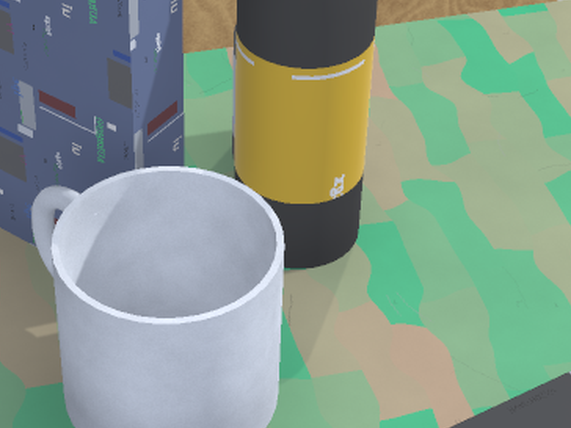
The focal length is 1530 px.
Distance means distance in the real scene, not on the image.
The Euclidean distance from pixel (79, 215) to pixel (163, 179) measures 4 centimetres.
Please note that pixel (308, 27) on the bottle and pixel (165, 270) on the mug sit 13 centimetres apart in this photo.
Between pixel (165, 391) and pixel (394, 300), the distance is 15.3 centimetres.
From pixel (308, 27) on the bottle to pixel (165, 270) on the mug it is 13 centimetres.
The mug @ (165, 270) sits 68.7 centimetres from the camera.
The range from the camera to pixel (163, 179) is 65.2 centimetres.
